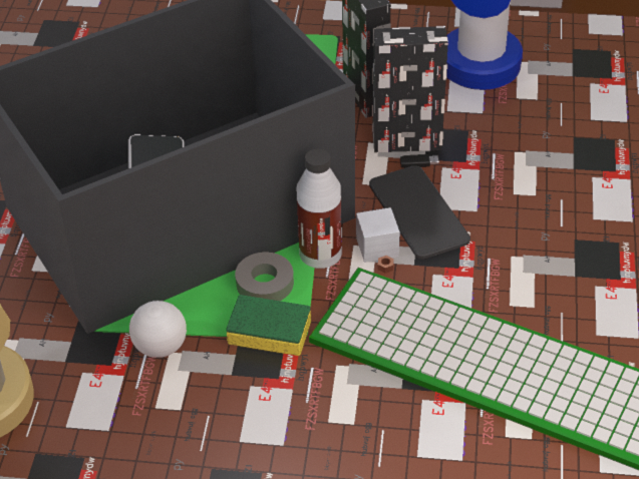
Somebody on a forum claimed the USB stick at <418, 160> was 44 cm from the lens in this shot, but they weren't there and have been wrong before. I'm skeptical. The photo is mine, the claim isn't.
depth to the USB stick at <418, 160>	186 cm
